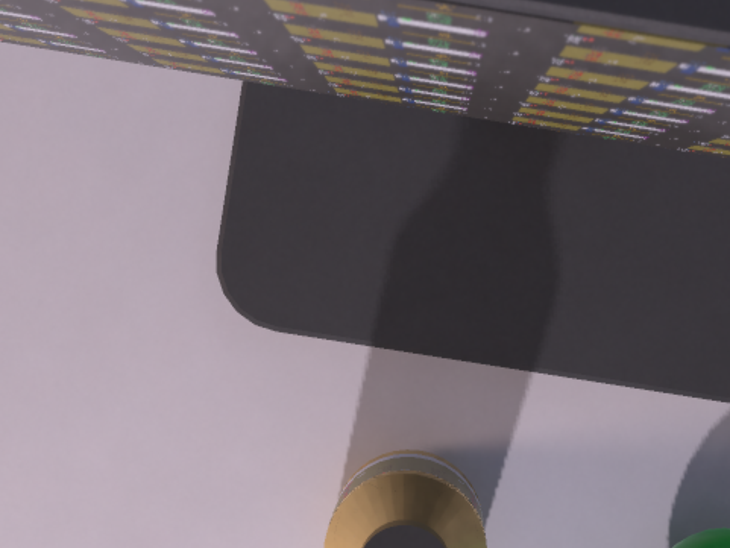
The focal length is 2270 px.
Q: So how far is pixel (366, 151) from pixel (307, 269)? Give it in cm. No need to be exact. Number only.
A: 5
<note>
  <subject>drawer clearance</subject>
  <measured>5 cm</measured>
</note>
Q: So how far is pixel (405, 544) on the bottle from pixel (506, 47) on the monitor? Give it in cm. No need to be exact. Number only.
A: 34
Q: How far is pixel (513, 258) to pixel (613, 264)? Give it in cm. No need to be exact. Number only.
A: 4
